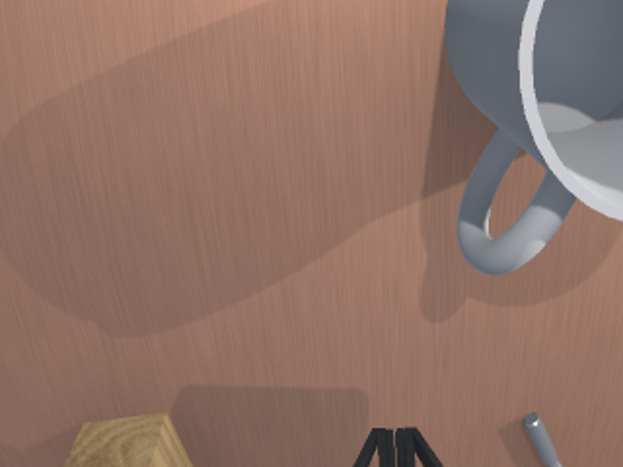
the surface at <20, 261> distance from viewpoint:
22.7 cm
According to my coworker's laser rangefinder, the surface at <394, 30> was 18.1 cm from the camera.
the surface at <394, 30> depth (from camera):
18.1 cm
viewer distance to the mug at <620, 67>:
17.8 cm
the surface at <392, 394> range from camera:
23.8 cm
